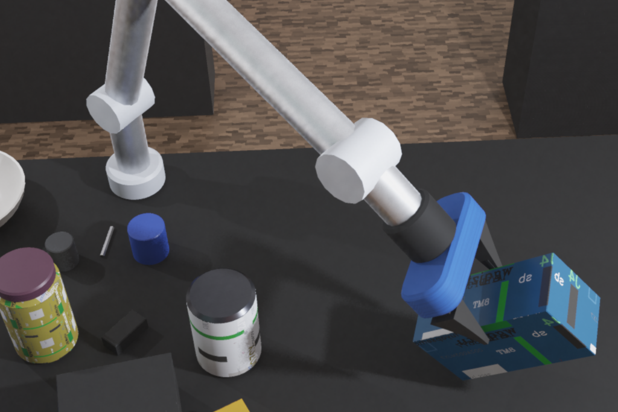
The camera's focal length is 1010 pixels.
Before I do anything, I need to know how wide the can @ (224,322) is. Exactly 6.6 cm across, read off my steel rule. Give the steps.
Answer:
Real span = 6.6 cm, as given
No estimate is needed, so the answer is 6.6 cm.
